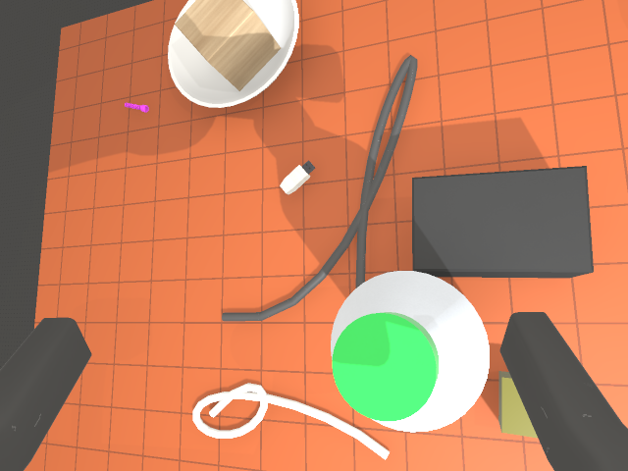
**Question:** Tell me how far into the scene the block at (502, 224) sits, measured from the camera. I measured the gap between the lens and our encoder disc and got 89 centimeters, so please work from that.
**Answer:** 21.6 centimeters

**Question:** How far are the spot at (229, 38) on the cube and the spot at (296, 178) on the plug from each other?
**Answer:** 10.6 centimeters

